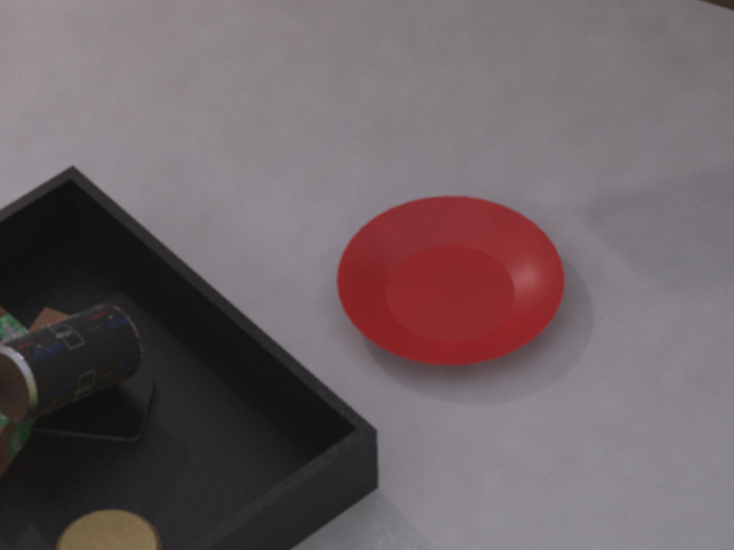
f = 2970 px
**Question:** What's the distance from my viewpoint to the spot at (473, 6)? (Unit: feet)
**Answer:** 9.2 feet, roughly.

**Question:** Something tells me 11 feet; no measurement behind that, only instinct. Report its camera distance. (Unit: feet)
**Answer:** I'd say 9.2 feet.

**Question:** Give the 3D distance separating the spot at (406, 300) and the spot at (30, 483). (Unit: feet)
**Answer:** ~1.2 feet

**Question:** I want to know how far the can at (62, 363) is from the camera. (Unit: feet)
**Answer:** That's 7.9 feet.

